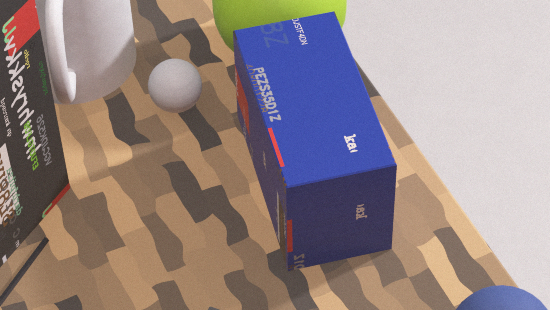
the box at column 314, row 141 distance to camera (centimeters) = 81
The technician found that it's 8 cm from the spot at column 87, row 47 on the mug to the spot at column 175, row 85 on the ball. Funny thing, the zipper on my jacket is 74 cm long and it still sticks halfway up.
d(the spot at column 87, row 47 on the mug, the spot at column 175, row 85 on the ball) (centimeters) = 8
